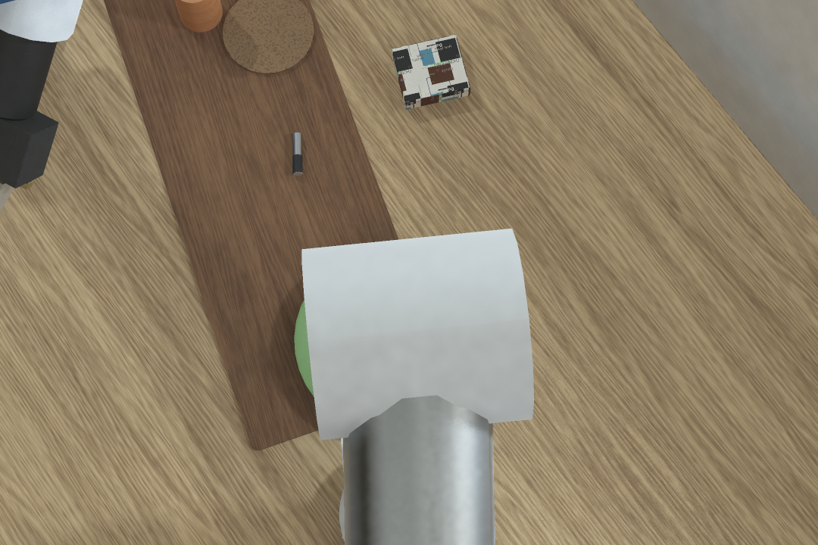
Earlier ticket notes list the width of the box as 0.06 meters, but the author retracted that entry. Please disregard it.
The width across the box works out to 0.07 meters.
